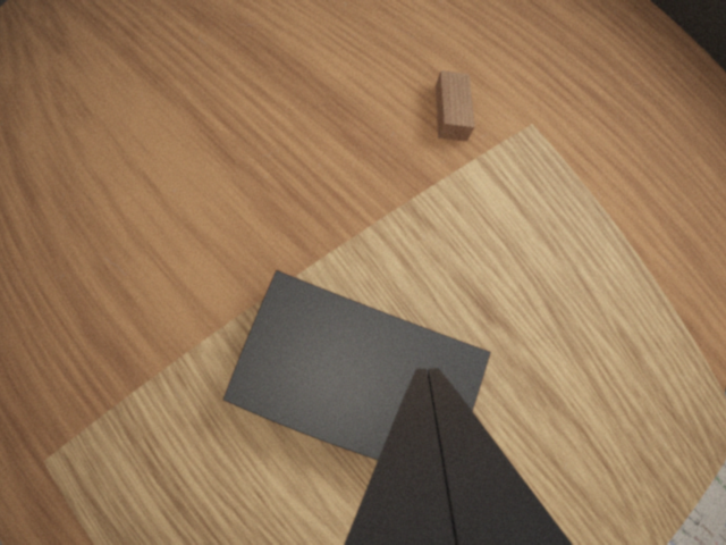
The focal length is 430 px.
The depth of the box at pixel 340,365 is 22.8 centimetres.
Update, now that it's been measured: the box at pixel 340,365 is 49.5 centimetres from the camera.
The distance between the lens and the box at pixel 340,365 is 49.5 centimetres.
